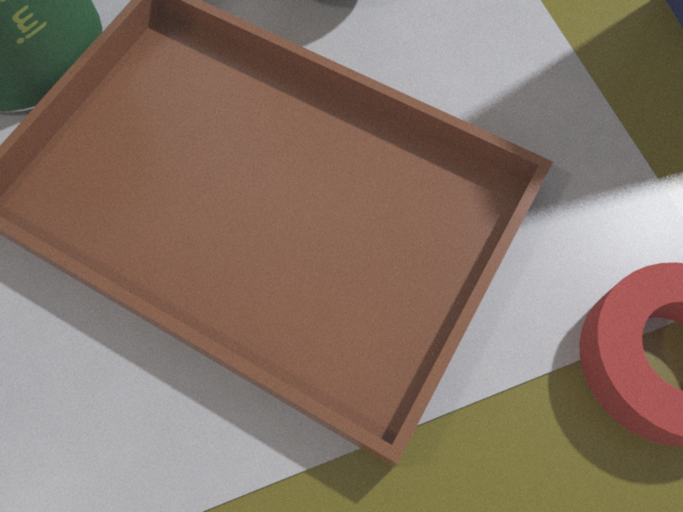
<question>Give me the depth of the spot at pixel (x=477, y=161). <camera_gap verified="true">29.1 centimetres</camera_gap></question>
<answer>29.1 centimetres.</answer>
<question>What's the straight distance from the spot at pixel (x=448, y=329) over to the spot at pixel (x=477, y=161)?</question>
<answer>Straight line: 8.1 centimetres.</answer>
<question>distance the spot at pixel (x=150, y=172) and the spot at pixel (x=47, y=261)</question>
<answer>Straight line: 5.9 centimetres.</answer>
